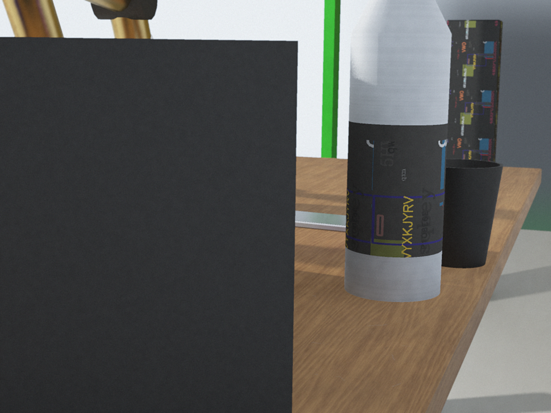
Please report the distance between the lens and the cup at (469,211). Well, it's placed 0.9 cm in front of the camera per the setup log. 0.9 cm can't be right. It looks like about 0.901 m.
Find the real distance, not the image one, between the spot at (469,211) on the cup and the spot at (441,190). 0.121 m
